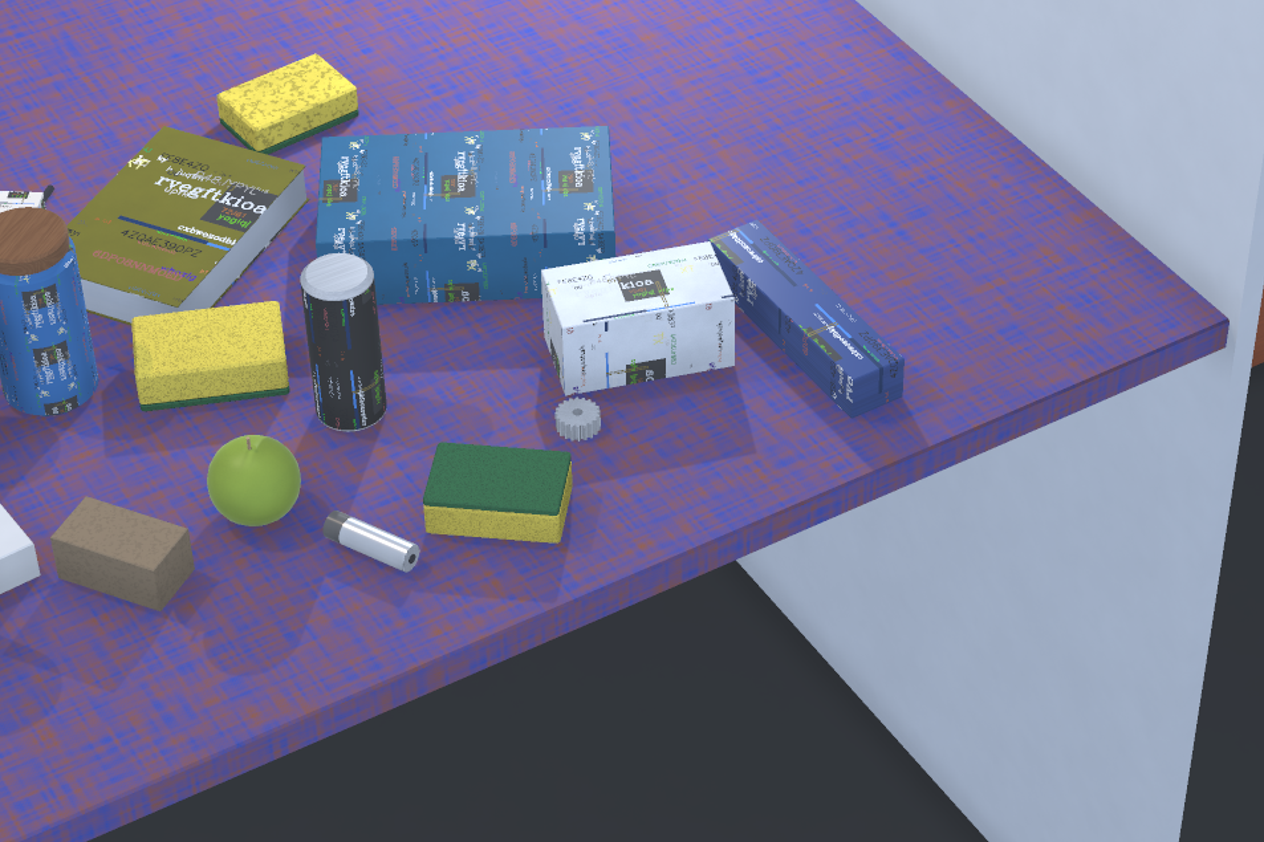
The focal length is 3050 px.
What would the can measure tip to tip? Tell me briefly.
About 0.14 m.
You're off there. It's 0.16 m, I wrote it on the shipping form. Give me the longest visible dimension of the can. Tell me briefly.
0.16 m, going by the figure you gave.
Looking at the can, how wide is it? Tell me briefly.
0.06 m
